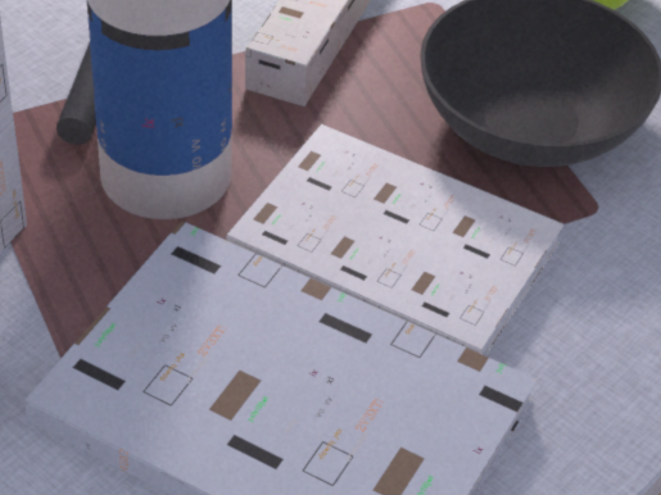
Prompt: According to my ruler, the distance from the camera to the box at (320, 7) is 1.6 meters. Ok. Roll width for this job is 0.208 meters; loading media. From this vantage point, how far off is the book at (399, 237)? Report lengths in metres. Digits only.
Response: 1.424

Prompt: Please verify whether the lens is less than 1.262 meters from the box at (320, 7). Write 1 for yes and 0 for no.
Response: 0

